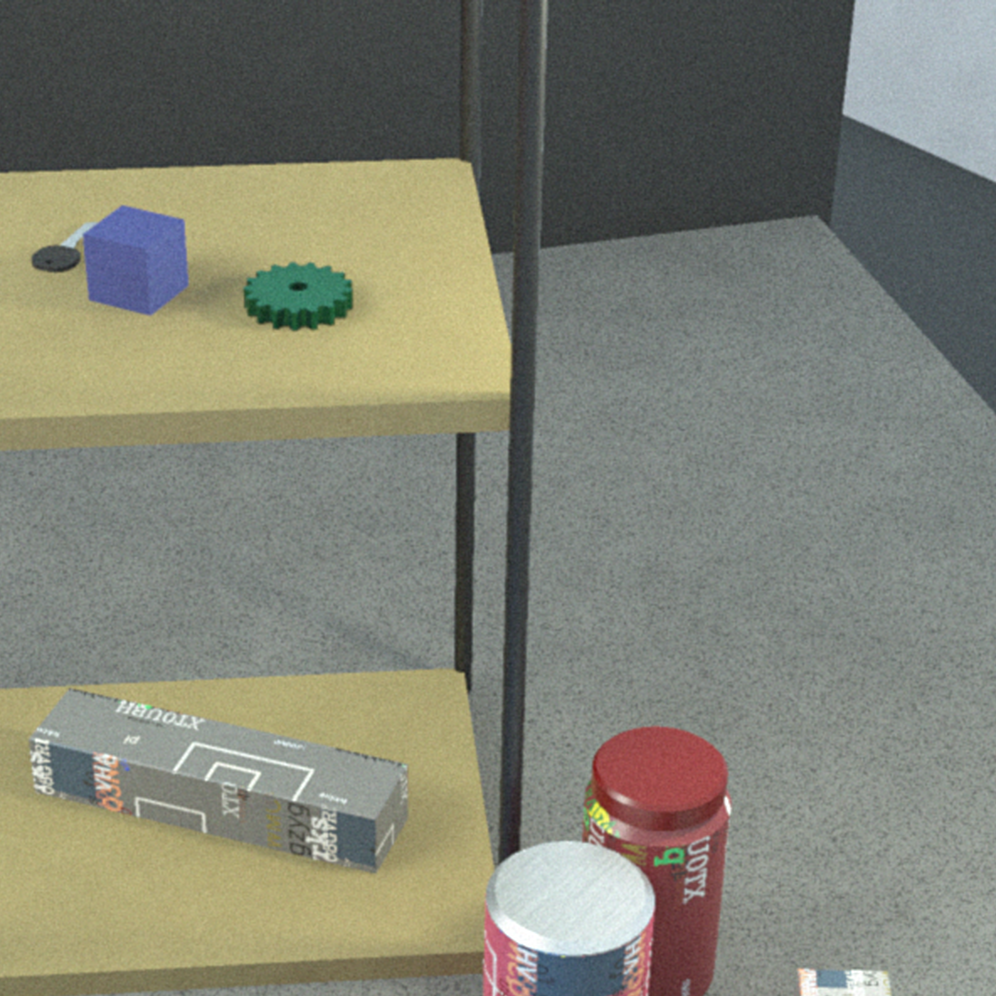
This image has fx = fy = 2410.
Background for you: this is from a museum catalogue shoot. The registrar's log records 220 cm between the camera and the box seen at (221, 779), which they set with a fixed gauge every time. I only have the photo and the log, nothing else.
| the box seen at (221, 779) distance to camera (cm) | 220 |
